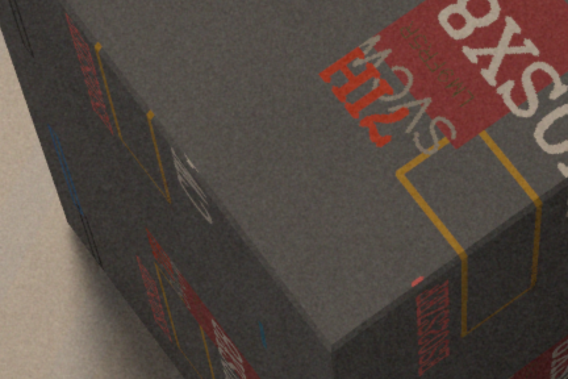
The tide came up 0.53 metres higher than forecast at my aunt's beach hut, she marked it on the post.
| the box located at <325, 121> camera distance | 0.45 metres. |
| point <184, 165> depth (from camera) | 0.45 metres. |
